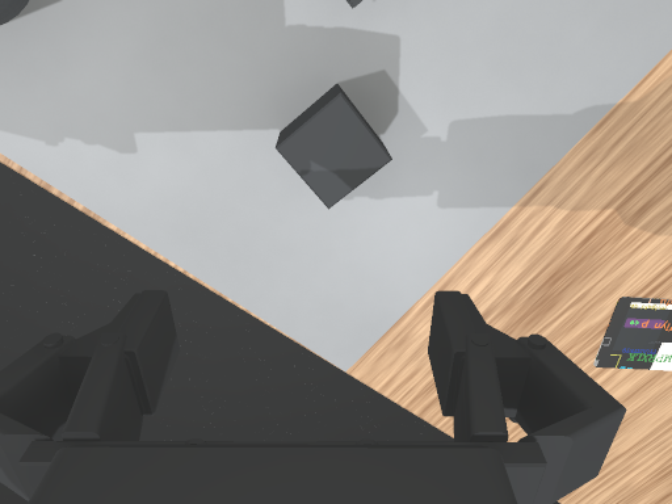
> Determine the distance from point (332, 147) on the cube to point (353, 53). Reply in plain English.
The 3D distance between point (332, 147) on the cube and point (353, 53) comes to 5.4 centimeters.
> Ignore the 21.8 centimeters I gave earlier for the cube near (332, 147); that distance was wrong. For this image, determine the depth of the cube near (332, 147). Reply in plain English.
The distance from the camera to the cube near (332, 147) is 21.3 centimeters.
